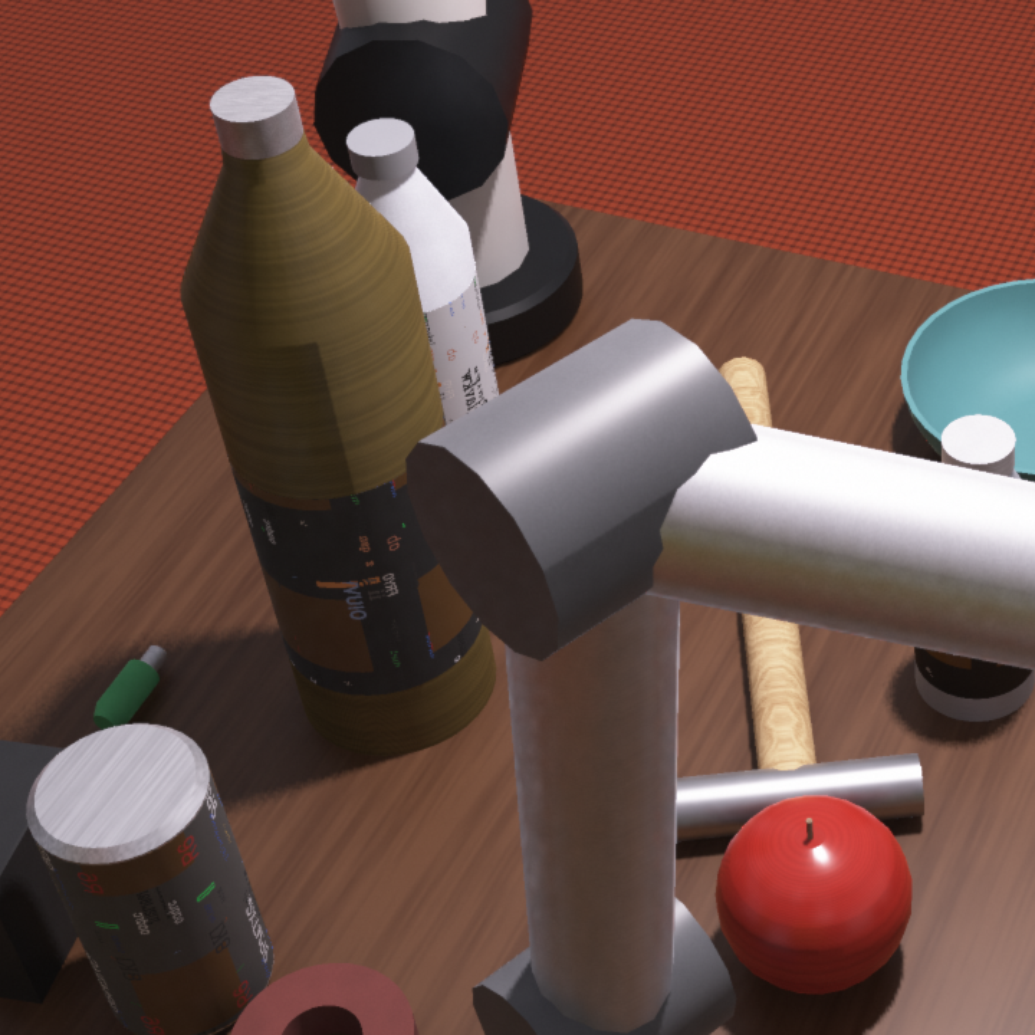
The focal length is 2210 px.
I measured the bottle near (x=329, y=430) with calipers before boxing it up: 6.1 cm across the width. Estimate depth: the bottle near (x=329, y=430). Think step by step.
Physical span = 6.1 cm (from the question)
Edges: (224, 446), (436, 382)
Span in pixels = sqrt((436 - 224)^2 + (446 - 382)^2) = 221 px
Depth = focal length * physical span / span in pixels = 2210 * 6.1 / 221 = 61.0 cm
